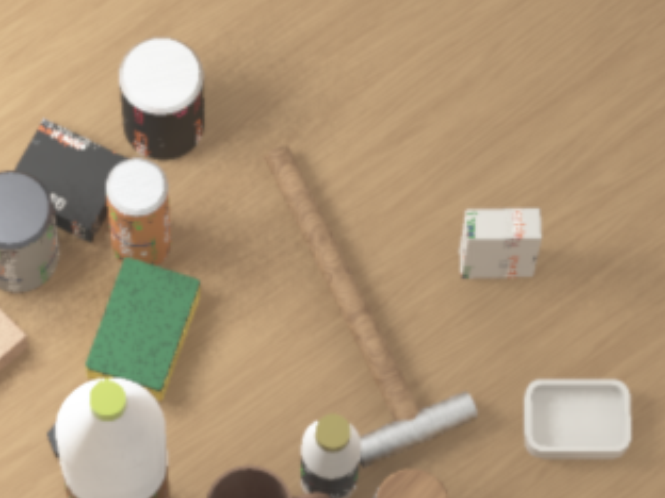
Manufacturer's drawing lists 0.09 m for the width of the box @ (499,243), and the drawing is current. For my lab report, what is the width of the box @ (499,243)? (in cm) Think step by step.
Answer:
Physical span = 9.0 cm (given)
So the width is 9.0 cm.
